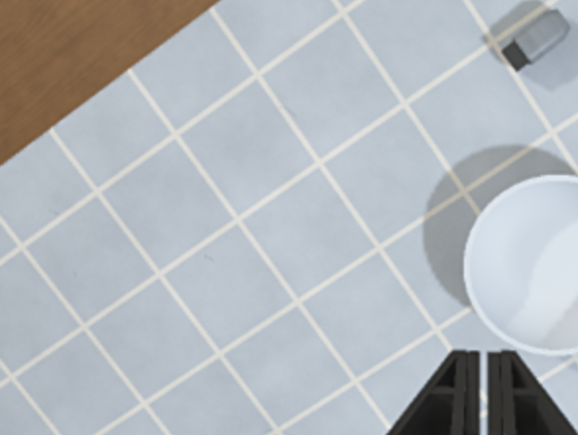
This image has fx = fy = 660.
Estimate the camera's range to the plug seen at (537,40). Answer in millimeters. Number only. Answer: 315
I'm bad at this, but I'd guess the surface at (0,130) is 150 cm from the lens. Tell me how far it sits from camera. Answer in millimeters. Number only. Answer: 1381
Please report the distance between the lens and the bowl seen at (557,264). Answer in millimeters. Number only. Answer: 343
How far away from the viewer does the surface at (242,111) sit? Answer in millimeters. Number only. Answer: 383
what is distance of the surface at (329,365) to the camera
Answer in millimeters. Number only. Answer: 396
